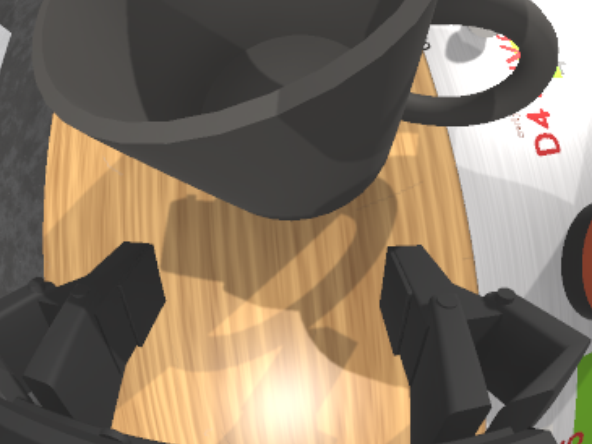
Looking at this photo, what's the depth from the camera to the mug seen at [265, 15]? around 117 mm
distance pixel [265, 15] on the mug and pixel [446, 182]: around 96 mm
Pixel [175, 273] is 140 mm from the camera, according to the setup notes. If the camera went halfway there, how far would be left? 70 mm
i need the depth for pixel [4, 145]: around 1030 mm
